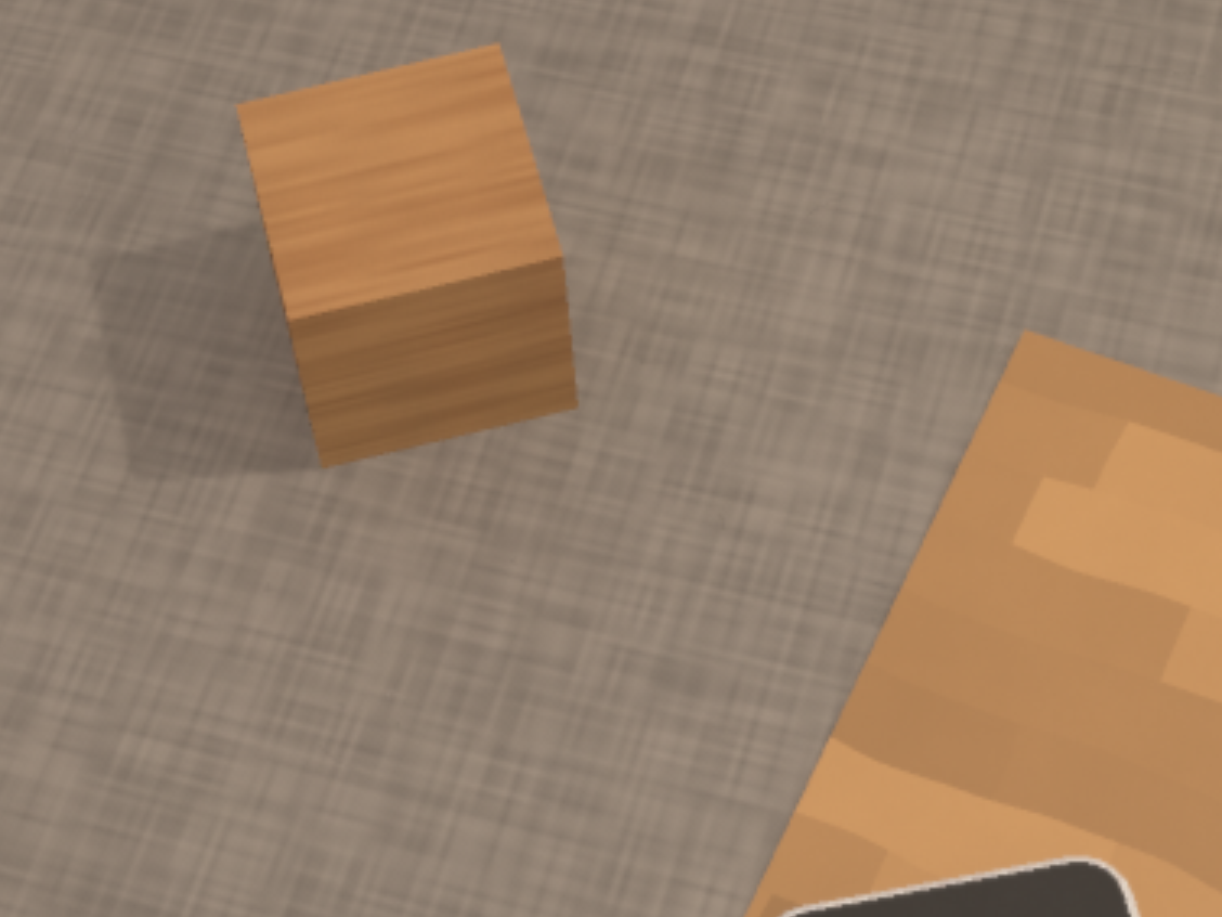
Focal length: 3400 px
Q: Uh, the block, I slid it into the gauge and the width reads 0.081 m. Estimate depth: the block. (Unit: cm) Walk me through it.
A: Physical size ≈ 8.1 cm, as given
Edges: (277, 287), (549, 222)
Size in pixels = √((549 - 277)² + (287 - 222)²) = 280 px
Depth = focal length · physical size / size in pixels = 3400 · 8.1 / 280 = 98.4 cm
